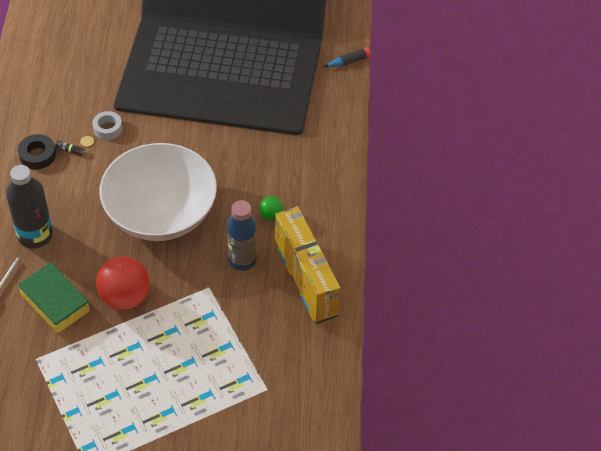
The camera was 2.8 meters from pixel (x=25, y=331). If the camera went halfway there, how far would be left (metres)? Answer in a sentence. That would be 1.4 meters.
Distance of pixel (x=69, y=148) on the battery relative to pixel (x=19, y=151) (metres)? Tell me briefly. Straight line: 0.12 meters.
